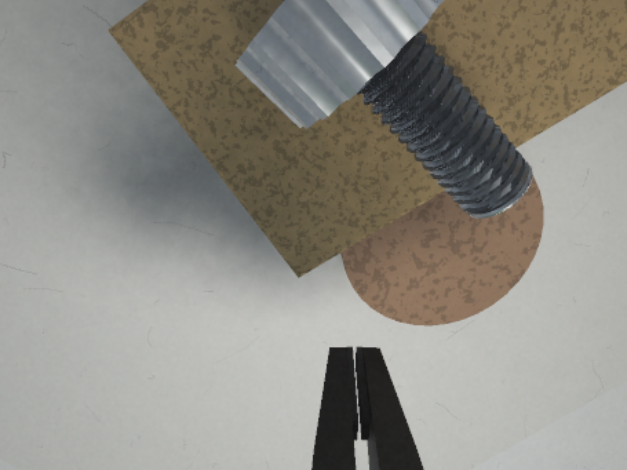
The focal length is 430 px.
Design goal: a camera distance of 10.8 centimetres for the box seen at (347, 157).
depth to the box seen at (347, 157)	6.4 centimetres.
